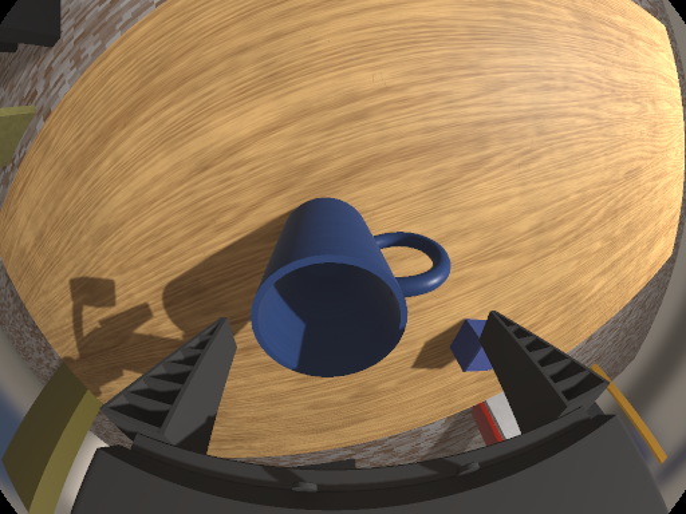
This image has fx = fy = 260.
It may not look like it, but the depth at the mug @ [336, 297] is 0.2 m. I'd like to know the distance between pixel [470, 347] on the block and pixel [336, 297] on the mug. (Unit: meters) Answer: 0.17 m
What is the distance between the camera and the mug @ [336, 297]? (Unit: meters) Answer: The depth is 0.2 m.
